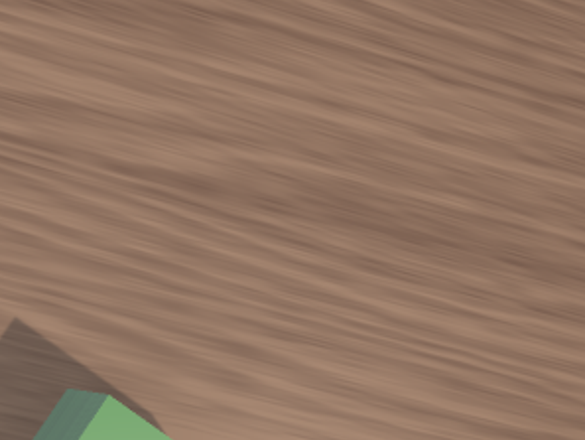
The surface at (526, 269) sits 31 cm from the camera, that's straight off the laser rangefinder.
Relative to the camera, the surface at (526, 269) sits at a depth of 31 cm.
